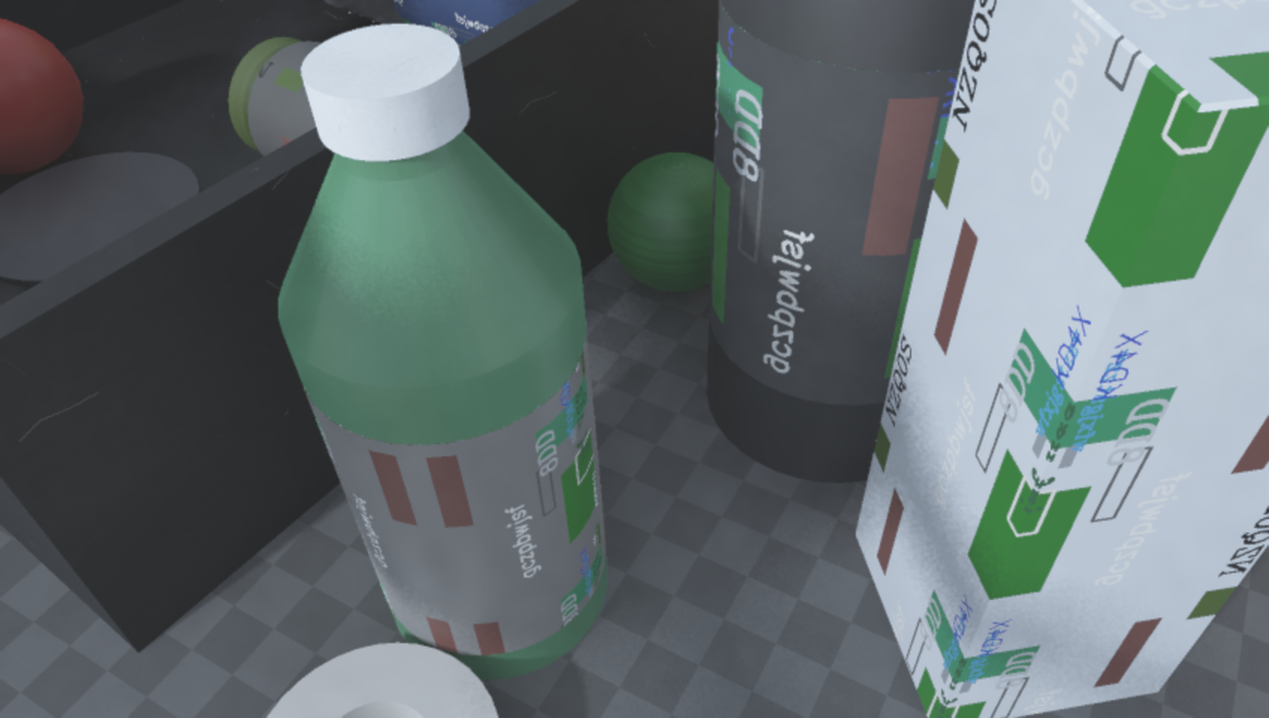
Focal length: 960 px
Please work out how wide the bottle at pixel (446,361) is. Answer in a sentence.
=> It measures about 65 millimeters.
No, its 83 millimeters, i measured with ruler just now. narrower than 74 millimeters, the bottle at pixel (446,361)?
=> no
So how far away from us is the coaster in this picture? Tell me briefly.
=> 580 millimeters.
